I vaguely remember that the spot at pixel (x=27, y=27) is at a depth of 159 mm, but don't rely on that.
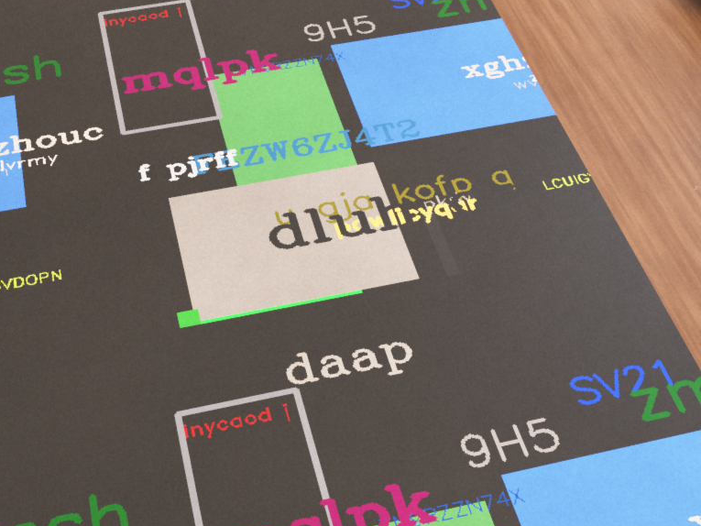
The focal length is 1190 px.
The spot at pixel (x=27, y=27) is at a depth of 332 mm.
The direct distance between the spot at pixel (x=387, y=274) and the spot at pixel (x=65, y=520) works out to 89 mm.
